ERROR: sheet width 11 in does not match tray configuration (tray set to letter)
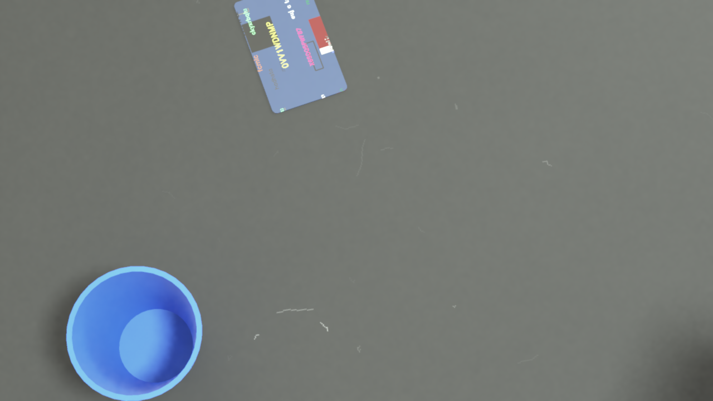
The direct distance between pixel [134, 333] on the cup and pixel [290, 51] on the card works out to 8.5 in.
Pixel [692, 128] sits 27.3 in from the camera.
